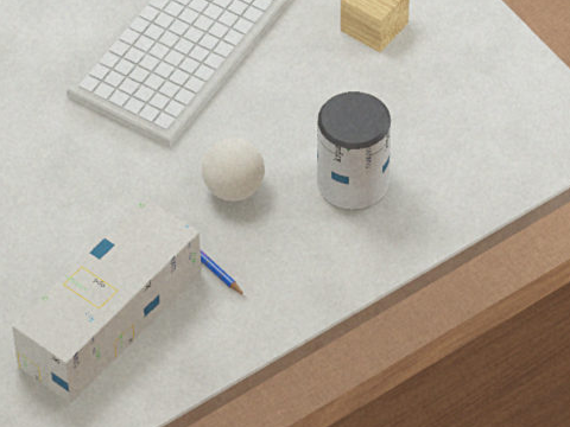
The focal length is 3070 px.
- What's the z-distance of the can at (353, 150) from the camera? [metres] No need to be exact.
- Roughly 3.1 m.
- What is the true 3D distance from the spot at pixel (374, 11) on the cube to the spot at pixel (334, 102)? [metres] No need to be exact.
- Roughly 0.2 m.
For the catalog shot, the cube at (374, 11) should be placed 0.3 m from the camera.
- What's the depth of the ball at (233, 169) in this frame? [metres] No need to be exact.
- Roughly 3.1 m.
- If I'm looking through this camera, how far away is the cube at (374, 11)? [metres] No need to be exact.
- Roughly 3.2 m.
